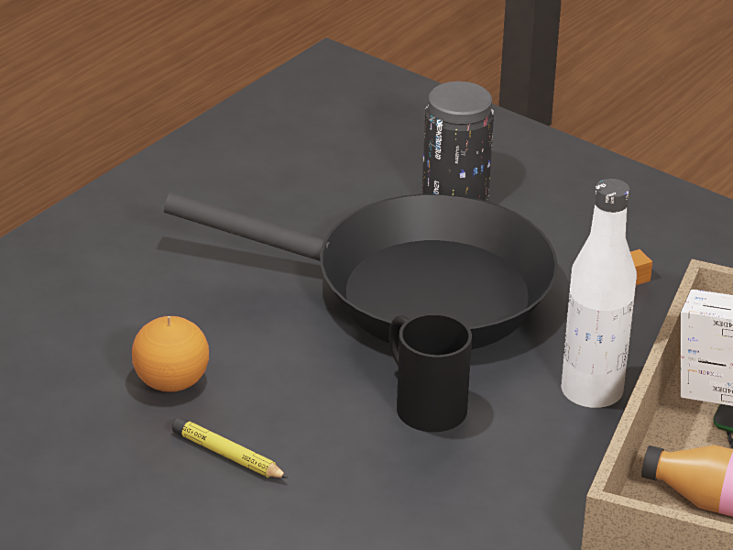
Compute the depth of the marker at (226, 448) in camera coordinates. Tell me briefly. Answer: About 2 meters.
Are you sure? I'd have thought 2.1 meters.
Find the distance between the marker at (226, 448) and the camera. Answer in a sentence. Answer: The depth is 2 meters.
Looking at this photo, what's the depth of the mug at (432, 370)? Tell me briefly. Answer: Close to 2 meters.
